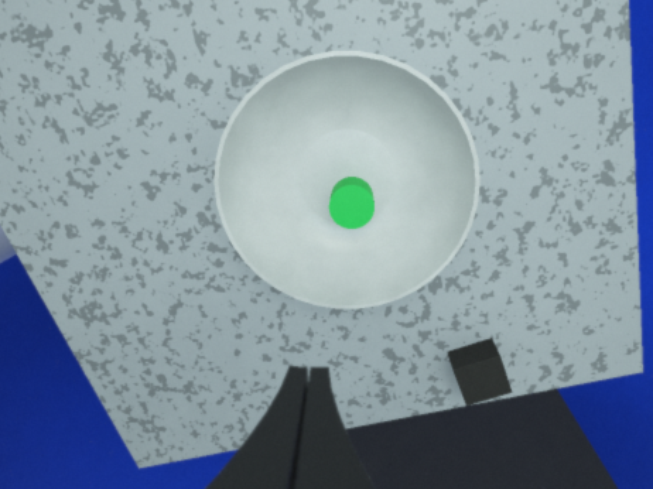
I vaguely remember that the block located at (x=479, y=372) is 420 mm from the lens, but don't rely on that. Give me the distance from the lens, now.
386 mm
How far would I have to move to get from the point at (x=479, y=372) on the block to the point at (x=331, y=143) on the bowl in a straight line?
231 mm
